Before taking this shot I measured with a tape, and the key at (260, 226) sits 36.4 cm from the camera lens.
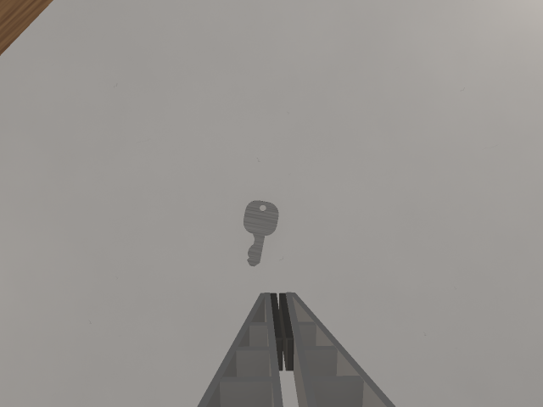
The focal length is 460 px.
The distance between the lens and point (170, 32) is 35.7 cm.
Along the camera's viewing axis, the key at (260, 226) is 36.4 cm out.
